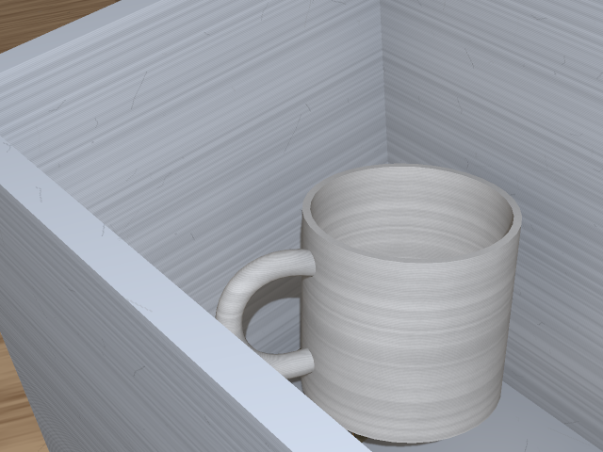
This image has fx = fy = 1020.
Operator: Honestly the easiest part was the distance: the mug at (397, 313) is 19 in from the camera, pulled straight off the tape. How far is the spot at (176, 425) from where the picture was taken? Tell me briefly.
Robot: The depth is 13.5 in.
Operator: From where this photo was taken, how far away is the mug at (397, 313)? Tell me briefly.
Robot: That's given as 19 in.
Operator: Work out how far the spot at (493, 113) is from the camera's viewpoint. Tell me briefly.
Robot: The camera is 21.3 in from the spot at (493, 113).
